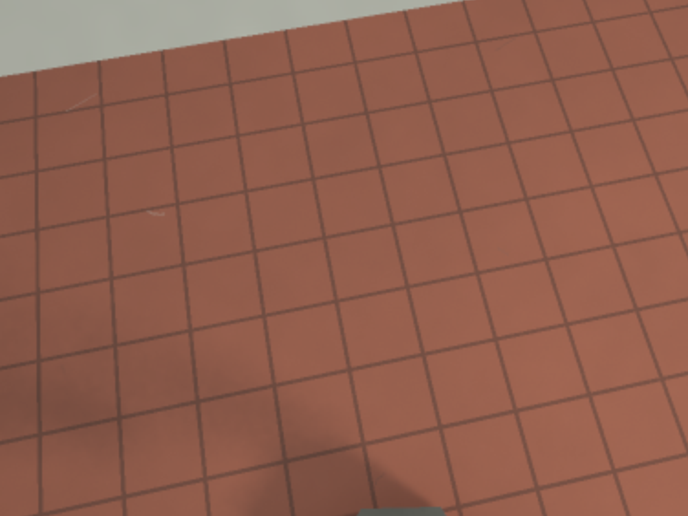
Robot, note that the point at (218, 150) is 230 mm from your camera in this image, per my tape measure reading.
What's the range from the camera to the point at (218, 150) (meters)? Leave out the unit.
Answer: 0.23
